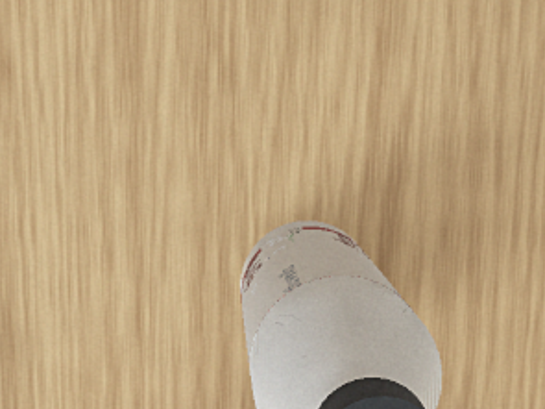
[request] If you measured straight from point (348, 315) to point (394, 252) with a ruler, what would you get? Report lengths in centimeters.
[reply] About 13.5 cm.
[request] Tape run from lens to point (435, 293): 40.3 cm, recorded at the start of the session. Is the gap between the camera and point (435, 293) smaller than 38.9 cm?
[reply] No.
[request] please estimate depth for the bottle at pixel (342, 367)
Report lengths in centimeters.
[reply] About 24.3 cm.
